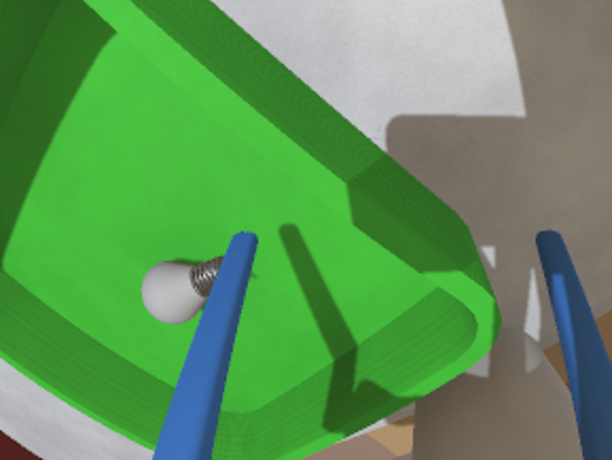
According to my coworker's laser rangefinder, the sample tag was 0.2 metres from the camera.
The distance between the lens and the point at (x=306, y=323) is 0.185 metres.
